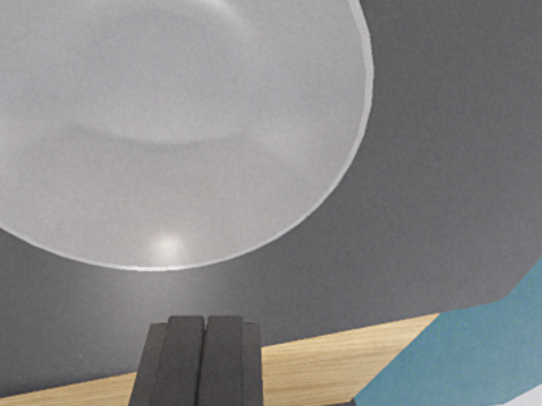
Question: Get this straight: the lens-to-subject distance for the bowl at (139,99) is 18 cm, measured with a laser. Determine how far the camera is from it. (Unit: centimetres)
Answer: 18

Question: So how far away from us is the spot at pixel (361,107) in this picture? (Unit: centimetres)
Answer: 16.2

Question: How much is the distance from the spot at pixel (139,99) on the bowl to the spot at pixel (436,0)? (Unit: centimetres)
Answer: 15

